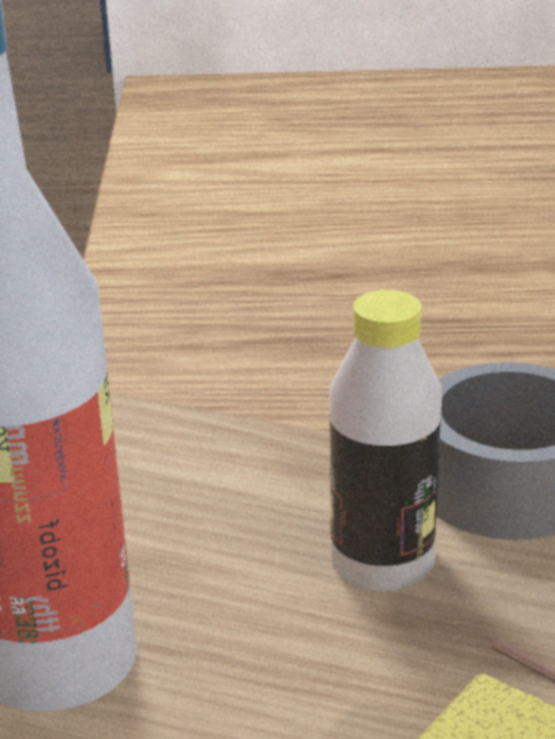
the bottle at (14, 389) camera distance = 56.9 centimeters
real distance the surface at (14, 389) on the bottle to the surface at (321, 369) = 35.8 centimeters
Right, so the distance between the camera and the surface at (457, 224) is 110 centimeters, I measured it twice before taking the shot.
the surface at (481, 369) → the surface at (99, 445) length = 27.7 centimeters
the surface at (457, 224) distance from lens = 110 centimeters
